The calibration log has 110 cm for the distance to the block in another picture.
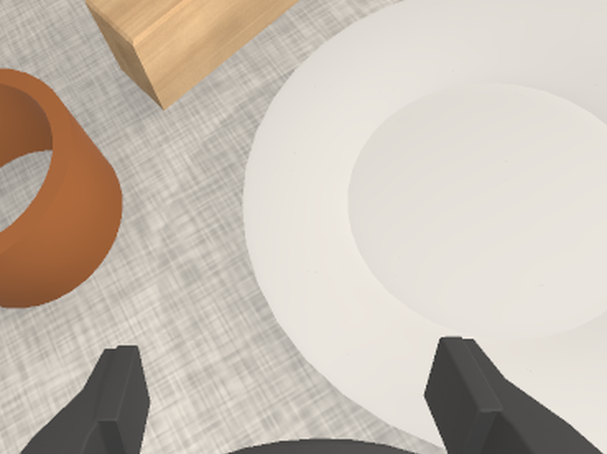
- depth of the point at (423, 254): 19.5 cm
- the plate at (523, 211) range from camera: 20.2 cm
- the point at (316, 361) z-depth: 16.6 cm
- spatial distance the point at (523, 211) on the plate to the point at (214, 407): 14.7 cm
